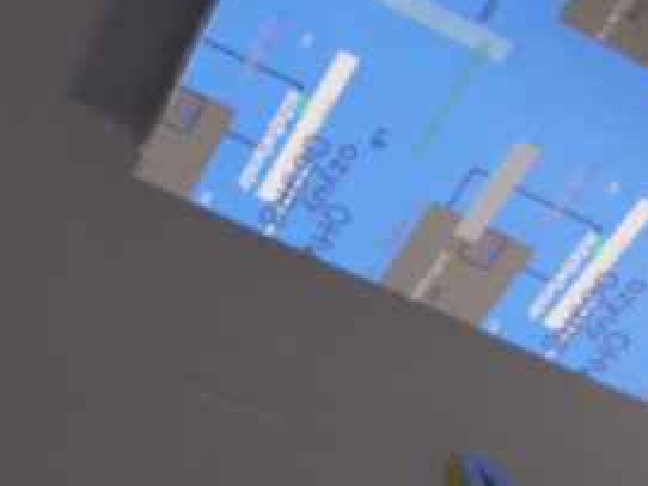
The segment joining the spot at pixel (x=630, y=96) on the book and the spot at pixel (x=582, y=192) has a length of 2.1 cm.
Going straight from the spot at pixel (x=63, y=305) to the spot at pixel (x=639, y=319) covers 12.3 cm.
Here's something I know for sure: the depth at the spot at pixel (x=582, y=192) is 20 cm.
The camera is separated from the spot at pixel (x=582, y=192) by 20 cm.
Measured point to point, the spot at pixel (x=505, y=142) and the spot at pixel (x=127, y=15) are 7.1 cm apart.
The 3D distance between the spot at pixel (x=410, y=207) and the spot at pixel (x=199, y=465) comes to 8.6 cm.
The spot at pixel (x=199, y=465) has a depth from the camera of 24.5 cm.
